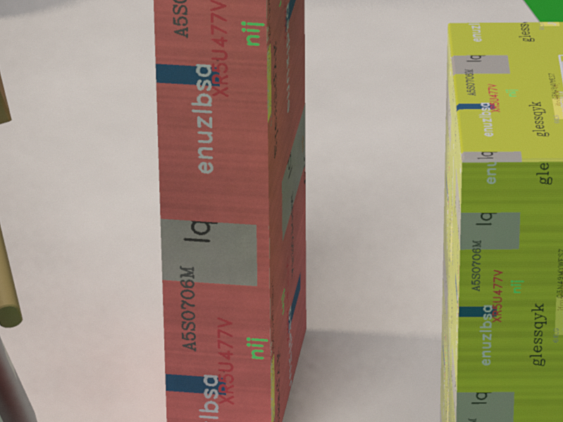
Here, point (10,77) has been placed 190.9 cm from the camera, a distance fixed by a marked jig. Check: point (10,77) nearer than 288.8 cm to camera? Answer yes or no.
Yes.

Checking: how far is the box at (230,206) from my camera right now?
Depth: 148 cm.

